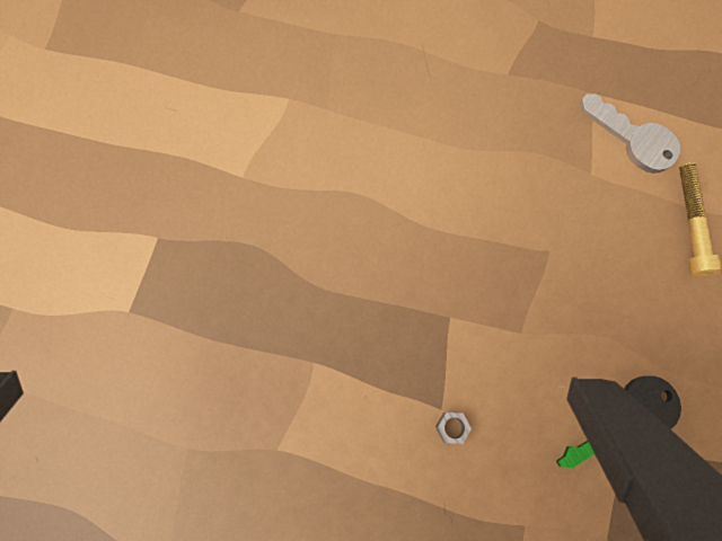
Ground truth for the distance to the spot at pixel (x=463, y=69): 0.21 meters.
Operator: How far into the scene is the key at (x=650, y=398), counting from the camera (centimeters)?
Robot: ~18 centimetres.
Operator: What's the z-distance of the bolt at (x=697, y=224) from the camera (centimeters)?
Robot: ~19.2 centimetres.
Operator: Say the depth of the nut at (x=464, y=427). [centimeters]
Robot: ~17.4 centimetres.
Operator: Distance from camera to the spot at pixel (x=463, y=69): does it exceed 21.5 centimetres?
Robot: No.
